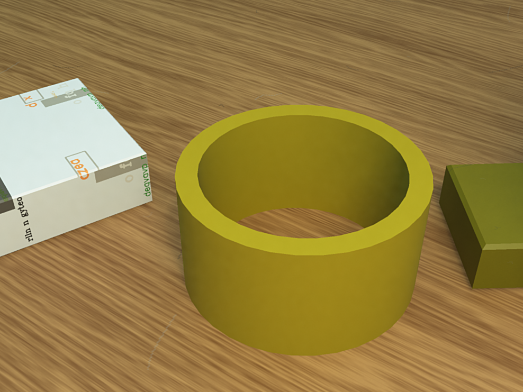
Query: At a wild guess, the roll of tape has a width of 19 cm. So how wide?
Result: 8.5 cm
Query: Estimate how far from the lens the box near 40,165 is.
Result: 29.8 cm
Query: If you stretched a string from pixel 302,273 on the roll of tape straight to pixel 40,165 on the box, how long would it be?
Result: 13.3 cm
